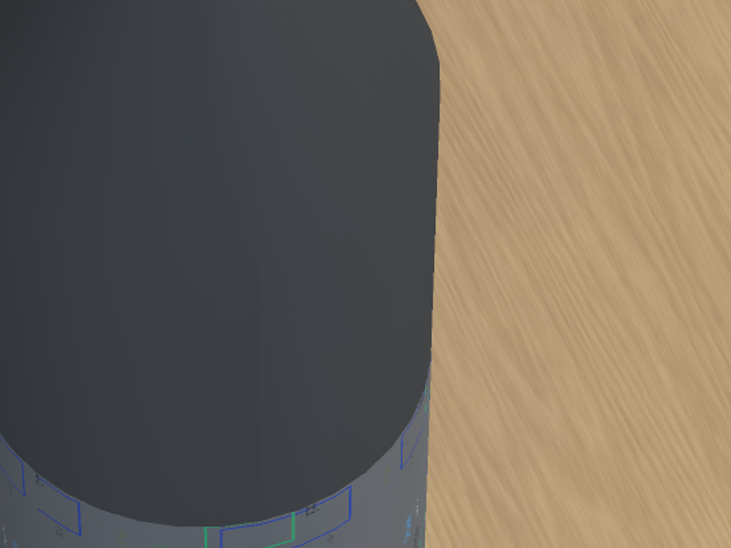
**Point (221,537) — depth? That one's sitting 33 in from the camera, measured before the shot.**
It's 33 in away.

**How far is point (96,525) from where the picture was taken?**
The depth is 33.1 in.

